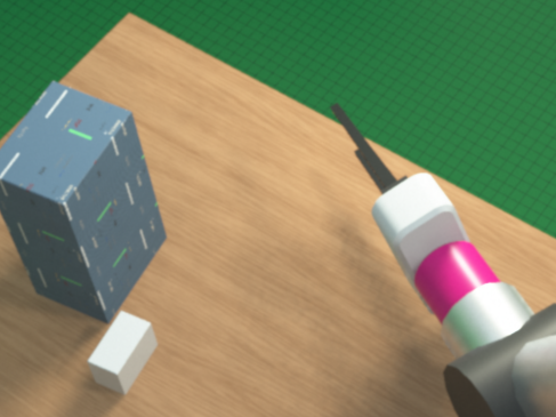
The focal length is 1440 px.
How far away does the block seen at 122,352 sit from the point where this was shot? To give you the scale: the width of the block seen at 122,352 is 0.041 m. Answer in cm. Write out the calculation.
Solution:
True span ~ 4.1 cm (from the question)
Edge pixels: (102, 339), (143, 365)
Span in the image = sqrt((143 - 102)**2 + (365 - 339)**2) = 49 px
Depth = focal length * true span / span in the image = 1440 * 4.1 / 49 = 120.5 cm
